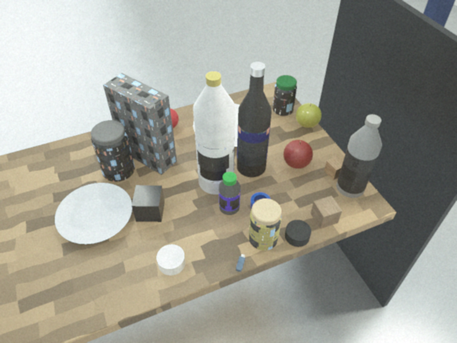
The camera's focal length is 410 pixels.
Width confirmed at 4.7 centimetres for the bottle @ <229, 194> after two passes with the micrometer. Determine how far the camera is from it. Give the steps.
Actual size = 4.7 cm (as stated)
Edge pixels: (218, 193), (240, 193)
Size in the image = 240 − 218 = 22 px
Distance = focal length × actual size / size in the image = 410 × 4.7 / 22 = 87.6 cm
